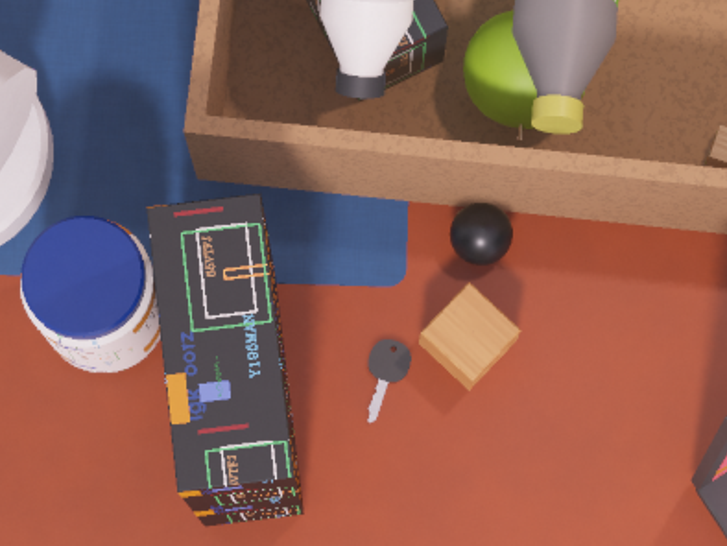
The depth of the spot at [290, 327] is 1.4 m.
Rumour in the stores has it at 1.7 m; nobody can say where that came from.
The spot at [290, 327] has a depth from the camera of 1.4 m.
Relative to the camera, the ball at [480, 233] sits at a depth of 1.4 m.
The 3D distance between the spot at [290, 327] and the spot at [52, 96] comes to 0.2 m.
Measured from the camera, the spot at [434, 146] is 1.3 m away.
